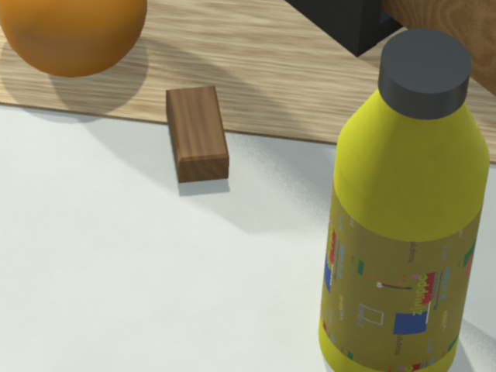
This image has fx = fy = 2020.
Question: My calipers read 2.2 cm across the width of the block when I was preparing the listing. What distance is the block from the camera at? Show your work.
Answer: Physical size = 2.2 cm (your figure)
Opposite edges: (170, 139), (223, 129)
Size in pixels = √((223 - 170)² + (139 - 129)²) = 54 px
Depth = focal length × physical size / size in pixels = 2020 × 2.2 / 54 = 82.3 cm
